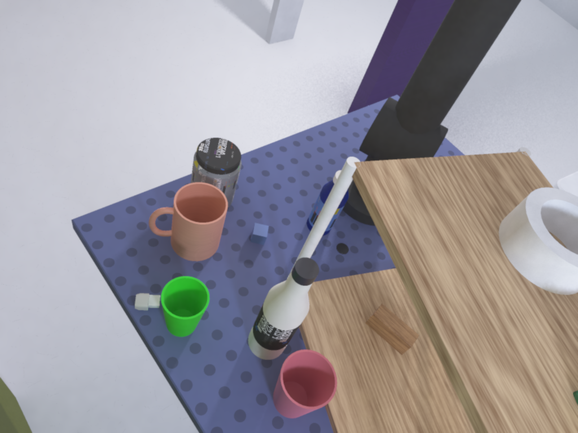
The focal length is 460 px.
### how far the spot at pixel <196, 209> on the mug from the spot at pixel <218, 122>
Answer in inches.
~47.5 in

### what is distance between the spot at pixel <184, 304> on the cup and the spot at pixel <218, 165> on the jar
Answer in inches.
~9.1 in

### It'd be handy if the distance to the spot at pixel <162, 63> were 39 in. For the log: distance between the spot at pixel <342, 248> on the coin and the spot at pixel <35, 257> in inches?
~39.6 in

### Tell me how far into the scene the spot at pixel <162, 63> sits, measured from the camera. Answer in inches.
~81.2 in

